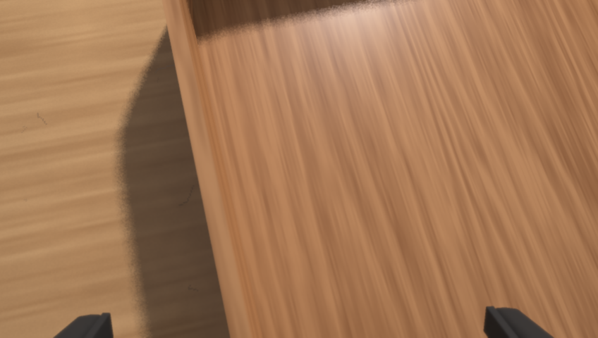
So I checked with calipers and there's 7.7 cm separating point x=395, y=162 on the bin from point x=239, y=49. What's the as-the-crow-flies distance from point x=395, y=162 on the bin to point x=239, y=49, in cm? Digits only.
7.7
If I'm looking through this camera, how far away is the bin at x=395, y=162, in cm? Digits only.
16.8
